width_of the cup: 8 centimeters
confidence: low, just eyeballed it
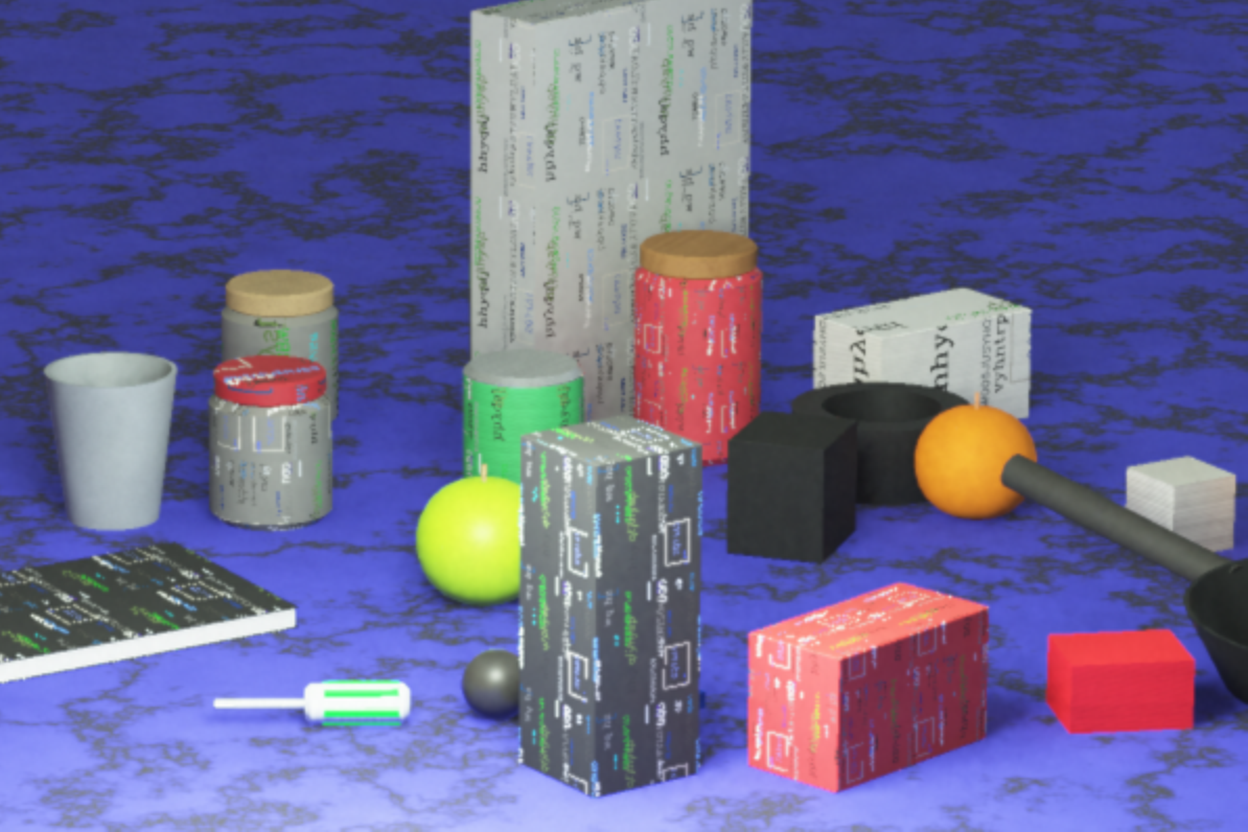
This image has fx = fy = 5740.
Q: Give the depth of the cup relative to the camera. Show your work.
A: True size ≈ 6.8 cm
Edge pixels: (55, 442), (166, 442)
Size in the image = 166 - 55 = 111 px
Depth = focal length * true size / size in the image = 5740 * 6.8 / 111 = 351.6 cm
